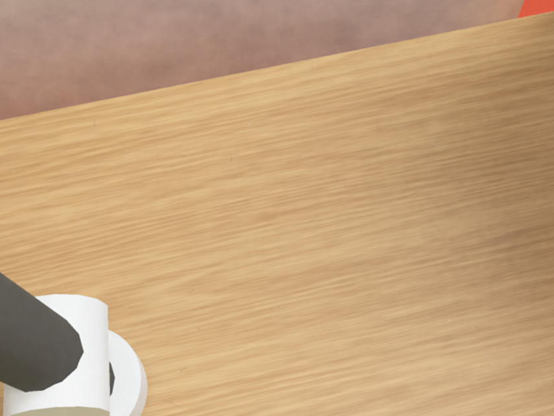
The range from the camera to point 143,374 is 572 mm.
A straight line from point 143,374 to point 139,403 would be 23 mm long.
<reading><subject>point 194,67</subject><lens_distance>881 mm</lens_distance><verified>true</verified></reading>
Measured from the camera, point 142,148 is 697 mm away.
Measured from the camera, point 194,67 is 881 mm away.
